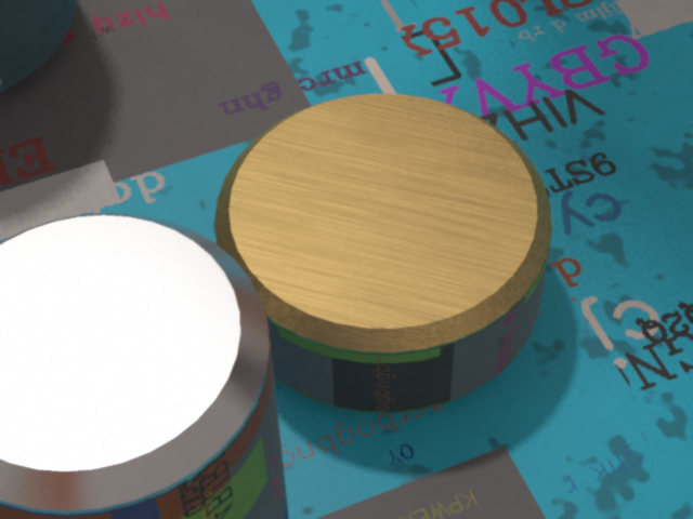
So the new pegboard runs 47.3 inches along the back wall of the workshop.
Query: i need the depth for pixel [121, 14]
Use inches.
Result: 17.4 inches
